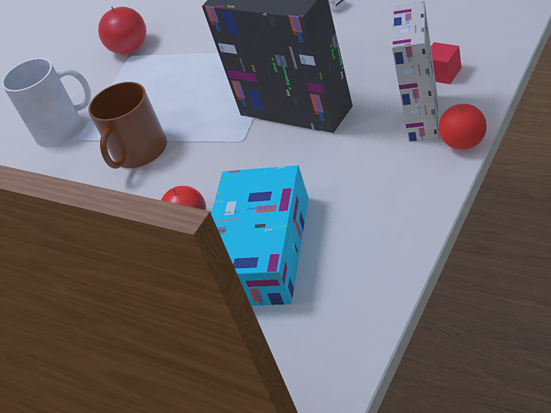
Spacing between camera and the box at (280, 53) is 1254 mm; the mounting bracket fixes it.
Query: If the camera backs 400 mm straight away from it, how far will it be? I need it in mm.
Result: 1654 mm
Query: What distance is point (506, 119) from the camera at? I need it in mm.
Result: 1271 mm
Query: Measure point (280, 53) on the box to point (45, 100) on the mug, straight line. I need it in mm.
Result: 450 mm
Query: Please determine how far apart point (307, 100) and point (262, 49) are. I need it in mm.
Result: 108 mm
